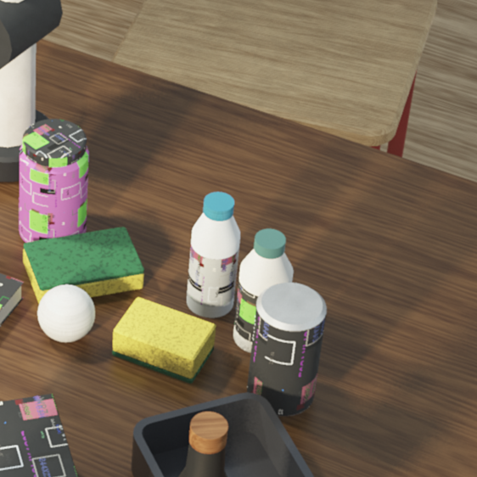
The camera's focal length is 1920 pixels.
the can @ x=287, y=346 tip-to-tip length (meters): 0.13
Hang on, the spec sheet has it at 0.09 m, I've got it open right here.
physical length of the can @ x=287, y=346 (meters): 0.09
